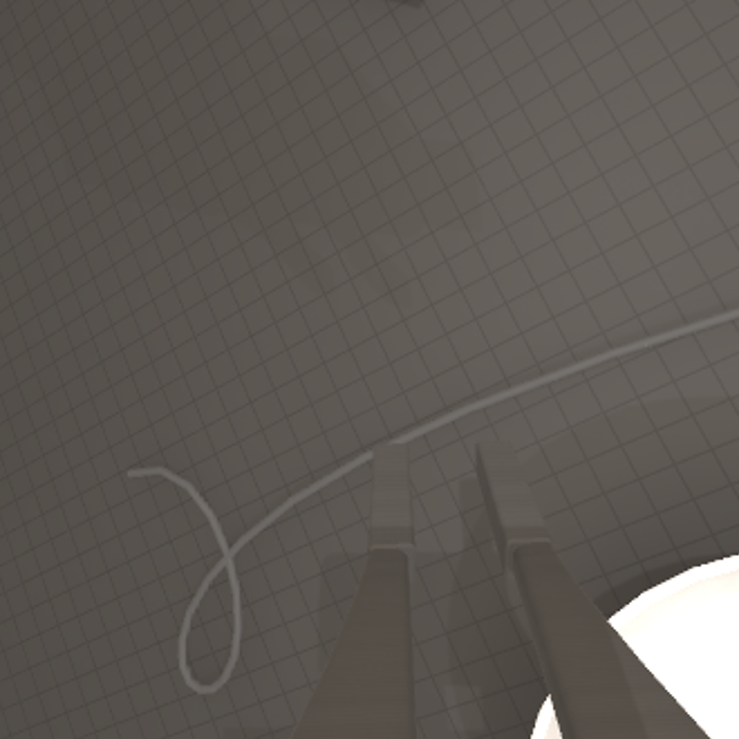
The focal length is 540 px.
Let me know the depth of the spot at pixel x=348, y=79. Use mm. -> 196
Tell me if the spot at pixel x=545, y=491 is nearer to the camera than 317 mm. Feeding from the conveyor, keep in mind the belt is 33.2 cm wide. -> yes
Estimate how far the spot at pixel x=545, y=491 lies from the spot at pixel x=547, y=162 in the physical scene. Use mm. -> 109
